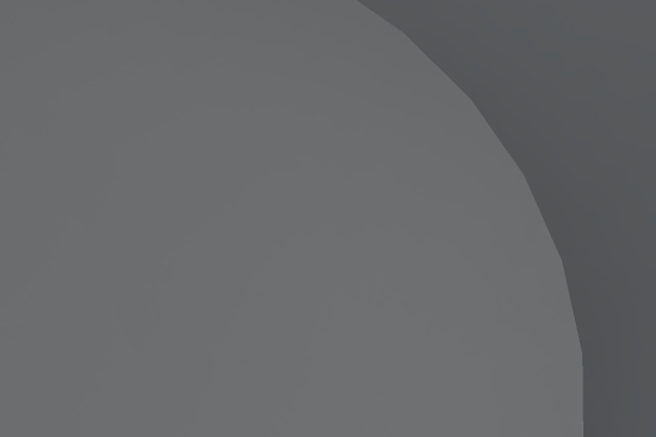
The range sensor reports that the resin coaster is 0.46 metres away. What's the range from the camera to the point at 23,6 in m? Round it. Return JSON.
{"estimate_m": 0.44}
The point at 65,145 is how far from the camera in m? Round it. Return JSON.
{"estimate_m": 0.43}
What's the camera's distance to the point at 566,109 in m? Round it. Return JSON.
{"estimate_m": 0.41}
